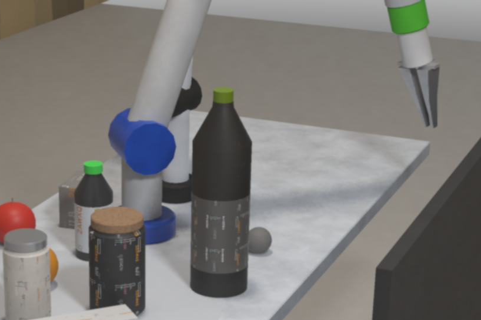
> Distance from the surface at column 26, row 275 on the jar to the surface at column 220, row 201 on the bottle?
1 foot.
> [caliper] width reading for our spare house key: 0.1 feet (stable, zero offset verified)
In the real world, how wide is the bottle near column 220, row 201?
0.3 feet.
